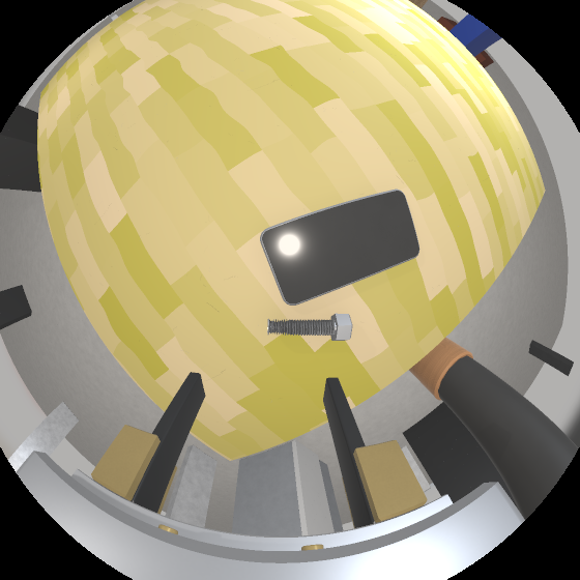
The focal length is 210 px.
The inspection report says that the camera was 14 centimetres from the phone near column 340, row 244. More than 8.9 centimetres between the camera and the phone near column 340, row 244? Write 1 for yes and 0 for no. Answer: 1
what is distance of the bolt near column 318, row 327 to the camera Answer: approx. 14.4 centimetres
